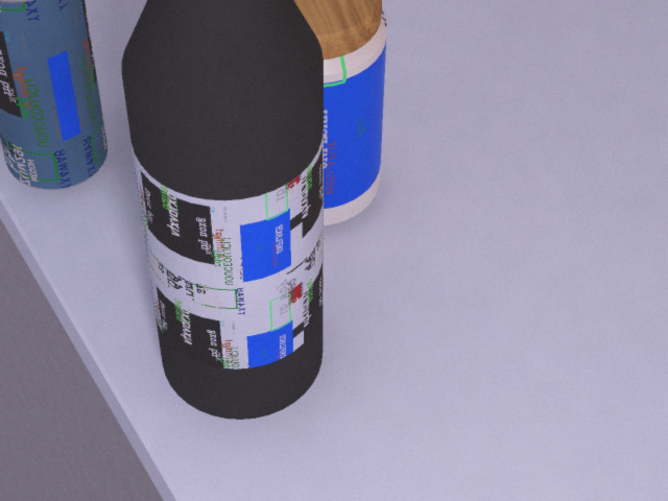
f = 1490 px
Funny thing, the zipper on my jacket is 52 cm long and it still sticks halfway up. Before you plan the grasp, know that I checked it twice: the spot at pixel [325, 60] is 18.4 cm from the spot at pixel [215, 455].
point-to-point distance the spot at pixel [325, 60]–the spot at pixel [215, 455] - 18.4 cm
